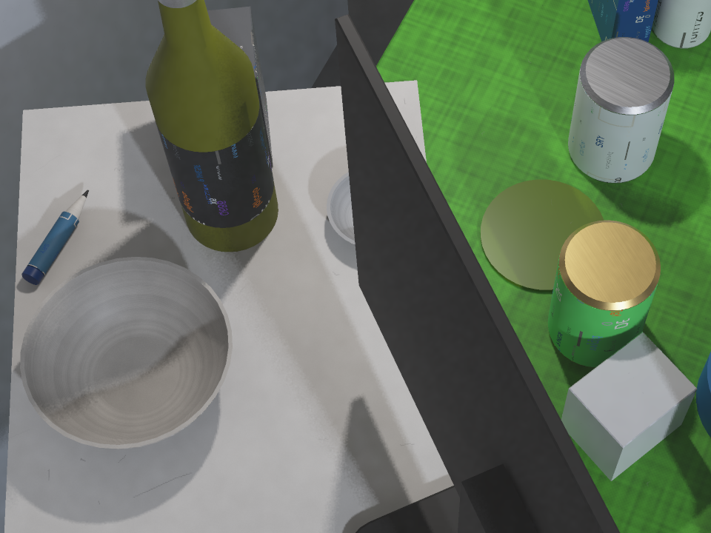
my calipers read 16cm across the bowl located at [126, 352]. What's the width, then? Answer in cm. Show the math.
Actual size = 16.0 cm, as given
Answer: 16.0 cm
